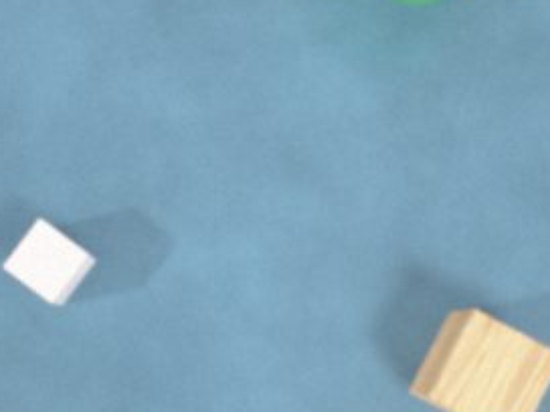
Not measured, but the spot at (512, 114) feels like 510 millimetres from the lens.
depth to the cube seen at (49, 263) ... 389 millimetres.
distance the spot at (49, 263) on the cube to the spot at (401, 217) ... 165 millimetres.
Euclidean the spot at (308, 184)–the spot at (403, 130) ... 53 millimetres.
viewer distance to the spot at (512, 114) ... 442 millimetres.
